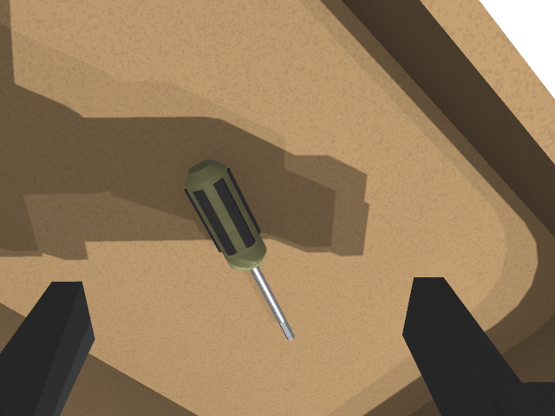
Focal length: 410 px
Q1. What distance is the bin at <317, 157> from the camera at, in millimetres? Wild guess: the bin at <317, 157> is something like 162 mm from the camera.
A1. 139 mm

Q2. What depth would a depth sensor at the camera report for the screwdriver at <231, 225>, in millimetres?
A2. 131 mm

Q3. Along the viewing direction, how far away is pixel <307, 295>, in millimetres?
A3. 164 mm

